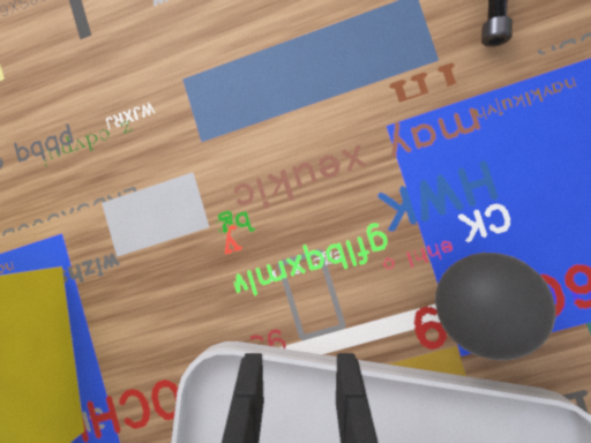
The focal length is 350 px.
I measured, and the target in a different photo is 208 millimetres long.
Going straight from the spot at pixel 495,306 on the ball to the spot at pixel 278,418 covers 113 millimetres.
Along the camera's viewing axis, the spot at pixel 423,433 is 165 millimetres out.
